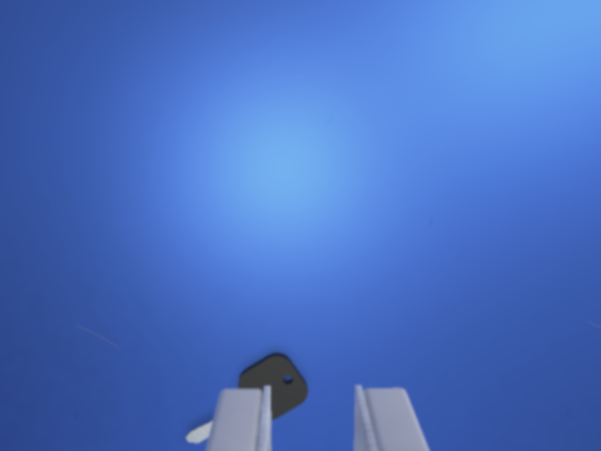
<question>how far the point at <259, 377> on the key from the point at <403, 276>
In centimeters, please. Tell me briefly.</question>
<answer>Somewhere around 6.8 centimeters.</answer>
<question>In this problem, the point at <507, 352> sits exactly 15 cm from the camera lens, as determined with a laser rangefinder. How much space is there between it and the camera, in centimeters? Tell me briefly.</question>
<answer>15 centimeters.</answer>
